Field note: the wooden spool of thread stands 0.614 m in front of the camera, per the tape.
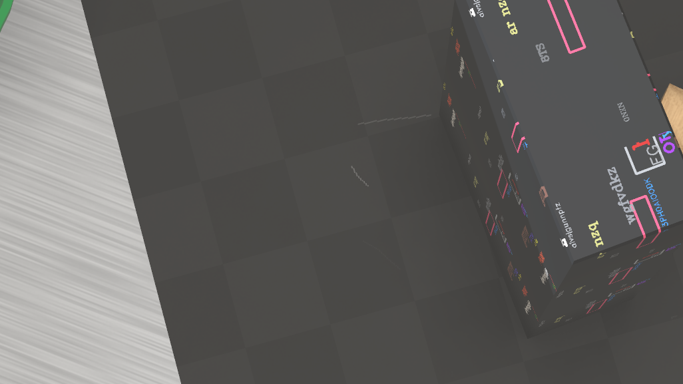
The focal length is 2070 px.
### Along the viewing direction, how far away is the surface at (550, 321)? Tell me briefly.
Roughly 0.692 m.

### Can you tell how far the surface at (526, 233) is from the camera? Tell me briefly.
Roughly 0.625 m.

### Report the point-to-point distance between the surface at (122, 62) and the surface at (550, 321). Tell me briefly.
Approximately 0.182 m.

